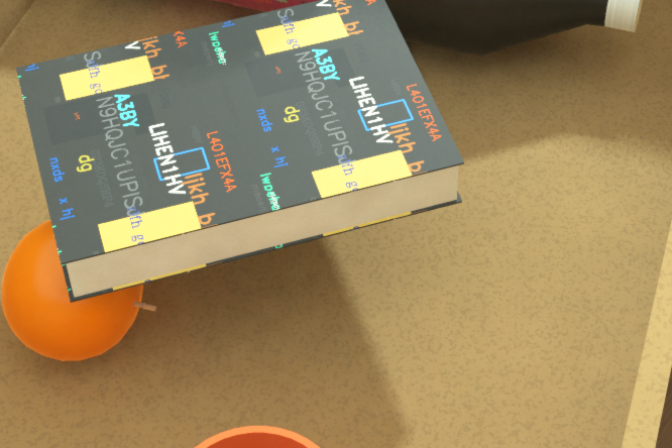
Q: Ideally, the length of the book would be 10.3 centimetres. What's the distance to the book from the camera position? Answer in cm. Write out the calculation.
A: Real size ~ 17.5 cm
Edge pixels: (42, 185), (431, 95)
Size in pixels = sqrt((431 - 42)**2 + (185 - 95)**2) = 399 px
Focal length ~ 1520 px
Depth = focal length * real size / size in pixels = 1520 * 17.5 / 399 = 66.7 cm
